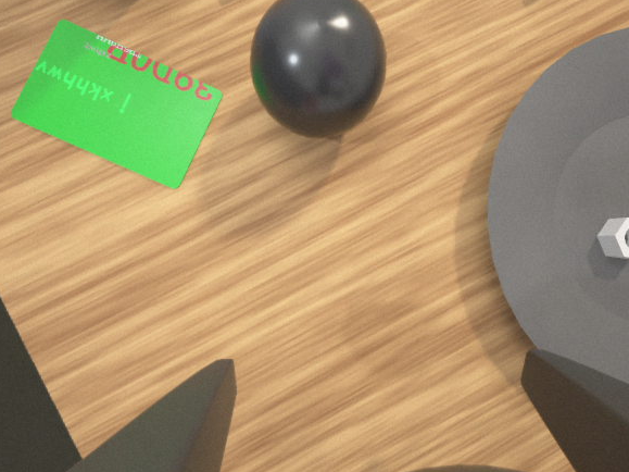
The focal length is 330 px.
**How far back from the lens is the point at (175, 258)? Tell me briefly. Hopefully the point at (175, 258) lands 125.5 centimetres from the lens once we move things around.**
The depth at the point at (175, 258) is 16.2 centimetres.

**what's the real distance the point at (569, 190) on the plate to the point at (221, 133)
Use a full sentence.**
Taking depth into account, the point at (569, 190) on the plate and the point at (221, 133) are 18 centimetres apart.

